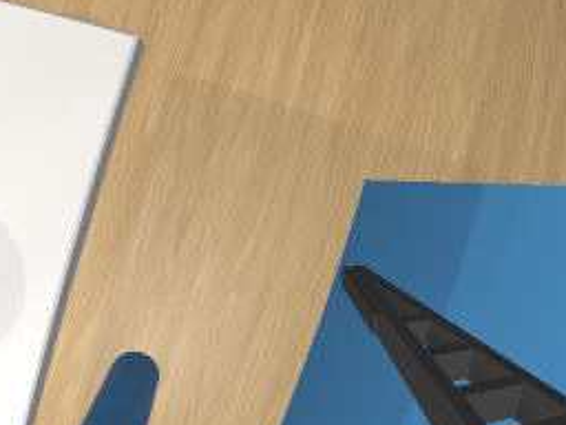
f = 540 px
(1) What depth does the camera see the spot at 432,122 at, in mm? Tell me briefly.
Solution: 975 mm from the camera.
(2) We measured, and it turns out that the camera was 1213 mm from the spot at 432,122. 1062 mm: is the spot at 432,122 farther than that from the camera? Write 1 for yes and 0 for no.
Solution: 1
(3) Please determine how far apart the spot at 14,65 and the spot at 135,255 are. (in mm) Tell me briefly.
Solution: Straight line: 857 mm.
